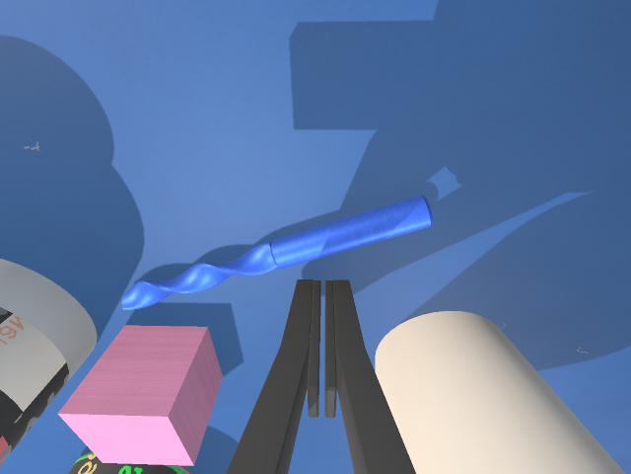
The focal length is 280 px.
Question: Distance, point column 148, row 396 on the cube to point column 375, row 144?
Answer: Looks like 99 millimeters.

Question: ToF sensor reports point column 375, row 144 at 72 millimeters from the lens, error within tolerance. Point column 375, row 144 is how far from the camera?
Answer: The stated value is 72 millimeters.

